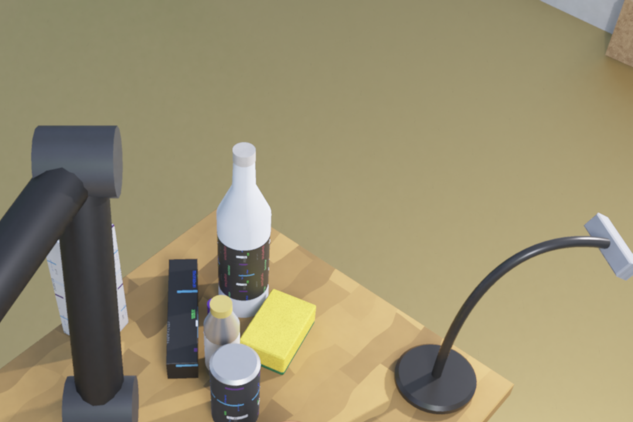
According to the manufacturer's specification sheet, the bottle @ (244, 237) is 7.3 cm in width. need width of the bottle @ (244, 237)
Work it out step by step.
True span: about 7.3 cm (given)
There's nothing to calculate: the width is 7.3 cm.
